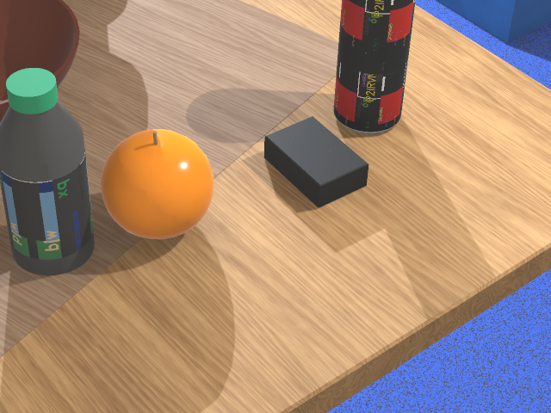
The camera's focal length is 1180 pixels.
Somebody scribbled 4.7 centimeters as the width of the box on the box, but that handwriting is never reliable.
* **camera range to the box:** 85.2 centimeters
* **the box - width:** 4.9 centimeters
